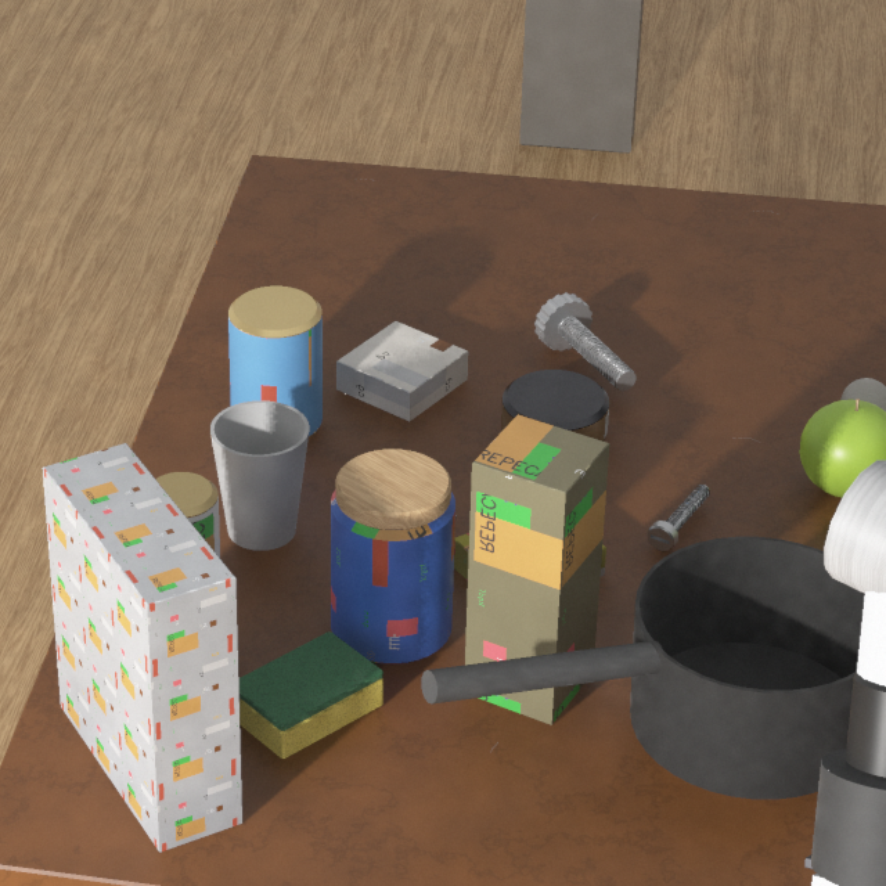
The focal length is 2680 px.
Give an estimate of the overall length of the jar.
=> 0.15 metres
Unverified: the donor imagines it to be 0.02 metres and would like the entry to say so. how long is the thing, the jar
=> 0.15 metres
